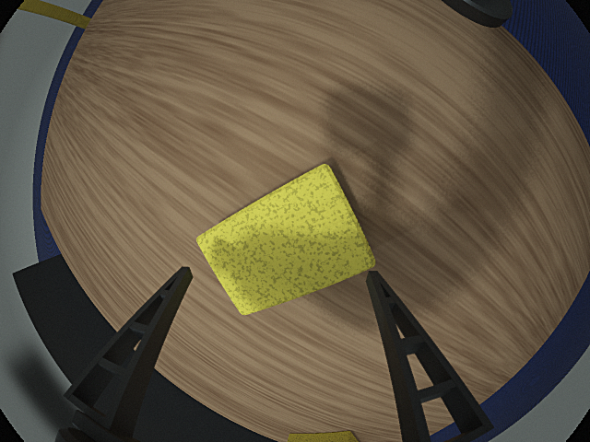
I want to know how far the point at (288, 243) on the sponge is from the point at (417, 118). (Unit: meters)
0.114 metres.
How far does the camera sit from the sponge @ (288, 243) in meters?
0.115 metres.
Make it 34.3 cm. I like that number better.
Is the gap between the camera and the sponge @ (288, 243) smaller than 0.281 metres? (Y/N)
Y.
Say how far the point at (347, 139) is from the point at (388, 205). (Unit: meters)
0.05 metres.
